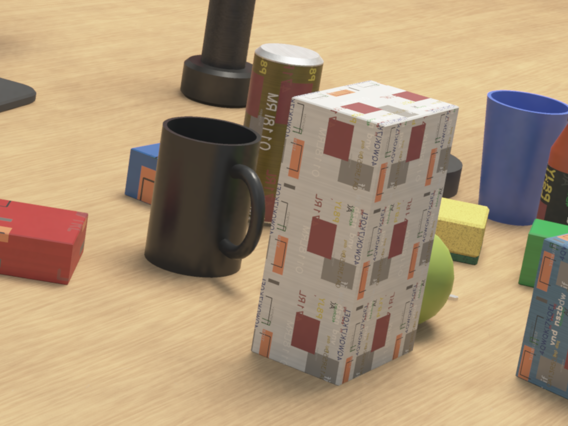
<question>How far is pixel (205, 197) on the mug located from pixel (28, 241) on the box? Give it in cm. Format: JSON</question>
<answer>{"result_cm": 12.7}</answer>
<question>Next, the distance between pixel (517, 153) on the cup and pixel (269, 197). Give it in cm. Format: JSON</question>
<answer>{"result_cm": 22.6}</answer>
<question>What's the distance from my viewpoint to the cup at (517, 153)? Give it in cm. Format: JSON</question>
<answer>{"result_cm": 148}</answer>
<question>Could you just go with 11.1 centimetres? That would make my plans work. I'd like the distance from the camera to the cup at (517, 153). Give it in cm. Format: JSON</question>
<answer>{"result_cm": 148}</answer>
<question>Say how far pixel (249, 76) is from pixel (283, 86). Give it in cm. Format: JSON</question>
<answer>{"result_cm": 37}</answer>
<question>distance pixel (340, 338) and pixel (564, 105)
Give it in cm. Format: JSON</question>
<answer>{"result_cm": 48}</answer>
